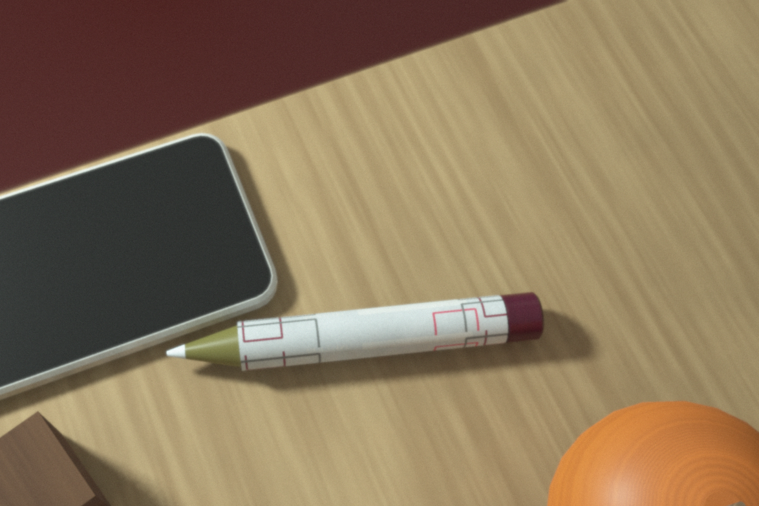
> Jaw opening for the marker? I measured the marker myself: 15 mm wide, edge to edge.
15 mm
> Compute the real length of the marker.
roughly 117 mm
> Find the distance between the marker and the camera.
roughly 290 mm
